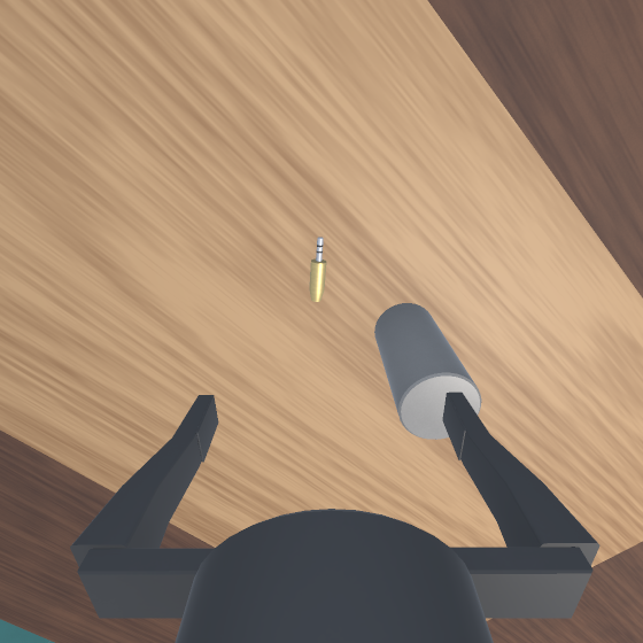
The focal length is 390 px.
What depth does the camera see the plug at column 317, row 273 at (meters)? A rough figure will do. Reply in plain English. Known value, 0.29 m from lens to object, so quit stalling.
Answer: The stated value is 0.29 m.
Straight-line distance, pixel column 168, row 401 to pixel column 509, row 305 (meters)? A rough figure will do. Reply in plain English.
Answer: I get 0.31 m.
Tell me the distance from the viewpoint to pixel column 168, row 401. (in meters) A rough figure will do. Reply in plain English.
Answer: That's 0.35 m.
